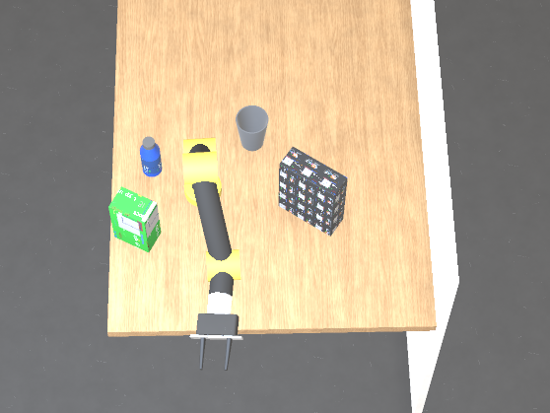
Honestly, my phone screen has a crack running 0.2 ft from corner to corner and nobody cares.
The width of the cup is 0.2 ft.
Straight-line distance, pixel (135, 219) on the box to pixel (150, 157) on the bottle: 0.7 ft.
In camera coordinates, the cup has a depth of 11.8 ft.
